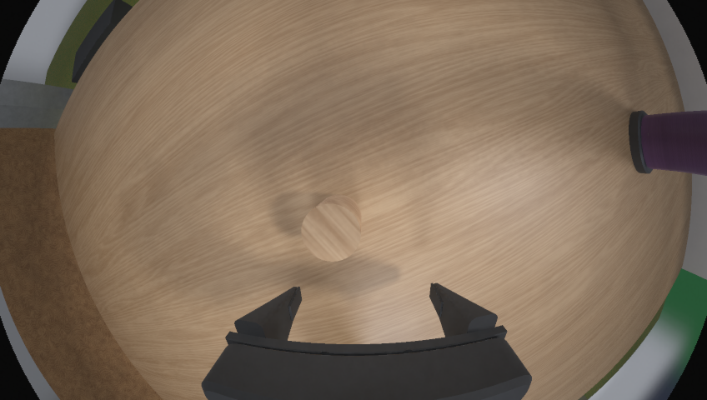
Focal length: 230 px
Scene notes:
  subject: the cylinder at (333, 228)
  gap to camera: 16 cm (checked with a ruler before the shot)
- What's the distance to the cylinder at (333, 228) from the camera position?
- 16 cm.
